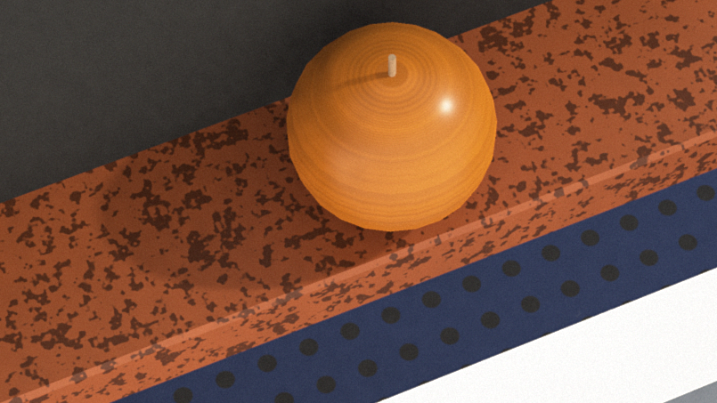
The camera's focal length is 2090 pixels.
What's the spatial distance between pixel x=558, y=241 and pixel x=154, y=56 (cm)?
78
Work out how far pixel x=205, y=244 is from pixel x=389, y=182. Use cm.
8
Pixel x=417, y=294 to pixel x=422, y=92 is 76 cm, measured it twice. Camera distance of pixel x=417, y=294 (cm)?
147
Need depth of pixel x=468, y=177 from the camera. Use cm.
73
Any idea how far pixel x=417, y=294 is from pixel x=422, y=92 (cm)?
76
